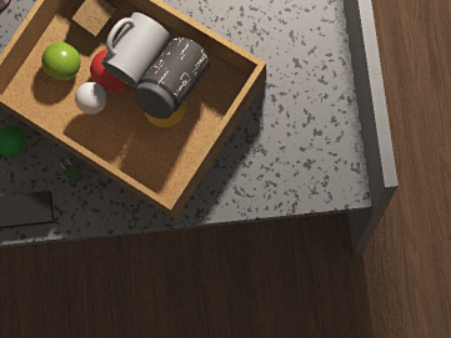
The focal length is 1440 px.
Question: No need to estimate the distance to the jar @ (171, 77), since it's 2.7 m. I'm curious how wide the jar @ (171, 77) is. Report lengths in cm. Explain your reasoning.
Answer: Distance from the camera ≈ 270.0 cm, as given
Endpoints: (152, 63), (190, 92)
Apparent size = √((190 − 152)² + (92 − 63)²) = 48 px
True size = distance from the camera × apparent size ÷ focal length = 270.0 × 48 ÷ 1440 = 9.0 cm
